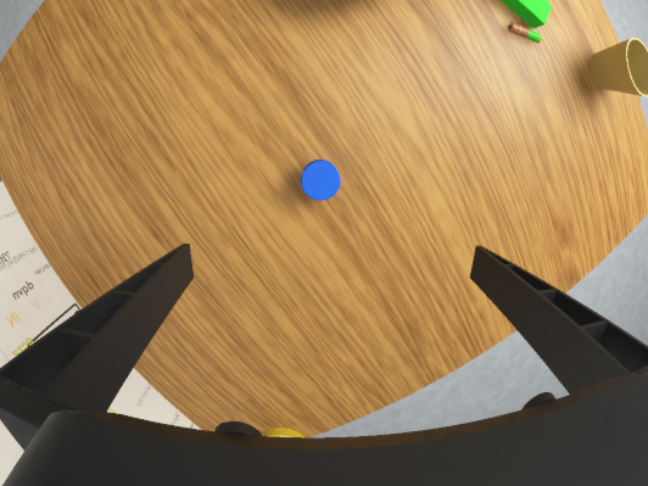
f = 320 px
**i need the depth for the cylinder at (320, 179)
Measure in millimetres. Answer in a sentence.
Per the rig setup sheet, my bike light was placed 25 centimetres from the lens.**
The z-distance from the camera to the cylinder at (320, 179) is 334mm.

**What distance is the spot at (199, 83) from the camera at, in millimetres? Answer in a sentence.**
In camera coordinates, the spot at (199, 83) has a depth of 323mm.

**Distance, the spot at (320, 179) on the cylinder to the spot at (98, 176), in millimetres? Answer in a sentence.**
The Euclidean distance from the spot at (320, 179) on the cylinder to the spot at (98, 176) measures 309mm.

